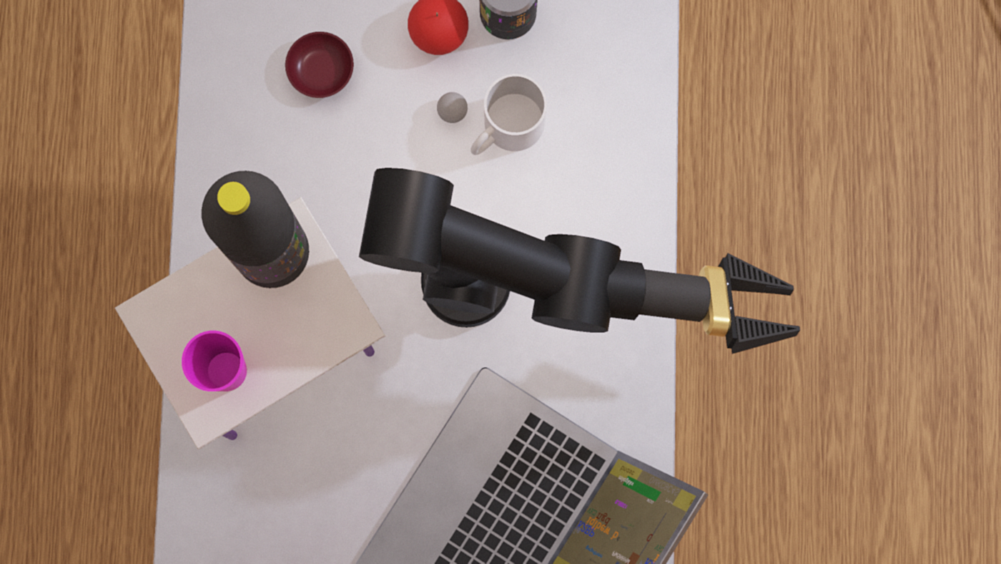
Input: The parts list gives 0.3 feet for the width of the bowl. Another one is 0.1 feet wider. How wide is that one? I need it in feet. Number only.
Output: 0.4
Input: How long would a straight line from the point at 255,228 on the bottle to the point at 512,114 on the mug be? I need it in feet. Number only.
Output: 2
